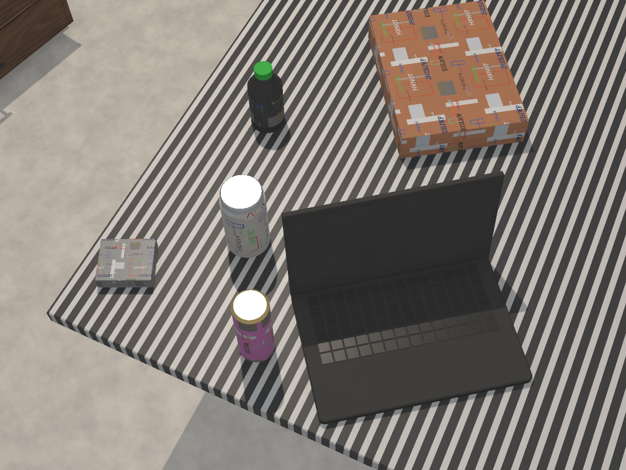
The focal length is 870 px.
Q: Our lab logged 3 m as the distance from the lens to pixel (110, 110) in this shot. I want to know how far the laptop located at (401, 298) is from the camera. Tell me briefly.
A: 1.691 m.
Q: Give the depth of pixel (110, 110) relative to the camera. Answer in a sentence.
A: It's 3 m, as stated.
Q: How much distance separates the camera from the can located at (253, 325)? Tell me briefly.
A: 1.503 m from the camera.
